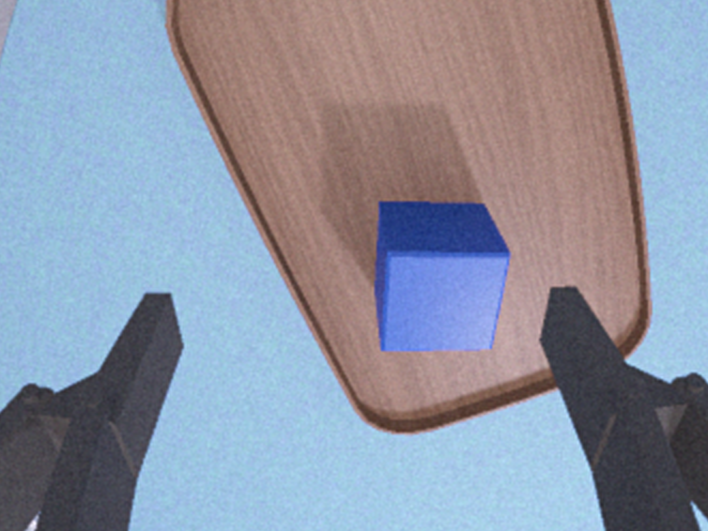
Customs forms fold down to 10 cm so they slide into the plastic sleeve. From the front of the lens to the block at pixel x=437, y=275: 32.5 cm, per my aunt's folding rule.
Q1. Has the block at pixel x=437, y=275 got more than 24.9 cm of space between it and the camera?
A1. Yes.

